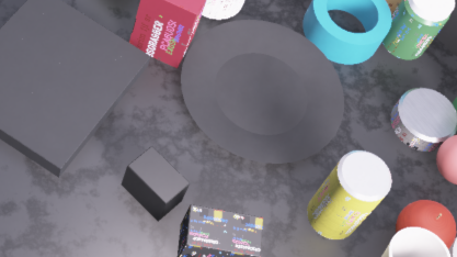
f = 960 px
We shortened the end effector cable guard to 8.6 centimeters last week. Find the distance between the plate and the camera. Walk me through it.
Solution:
True span ≈ 22.5 cm
Endpoints: (187, 53), (338, 129)
Span in pixels = √((338 - 187)² + (129 - 53)²) = 169 px
Distance = focal length × true span / span in pixels = 960 × 22.5 / 169 = 127.8 cm
